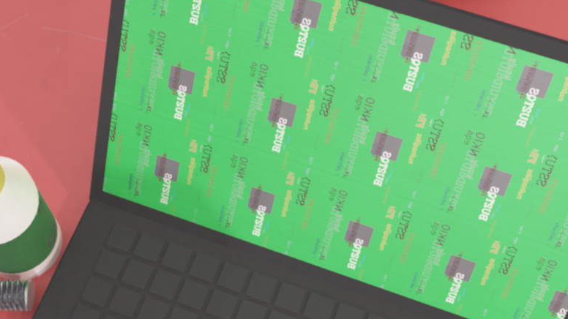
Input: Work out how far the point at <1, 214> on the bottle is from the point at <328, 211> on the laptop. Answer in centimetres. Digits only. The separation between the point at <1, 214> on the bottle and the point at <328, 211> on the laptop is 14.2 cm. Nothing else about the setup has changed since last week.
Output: 14.2
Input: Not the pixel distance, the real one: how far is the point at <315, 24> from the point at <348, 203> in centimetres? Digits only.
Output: 8.4
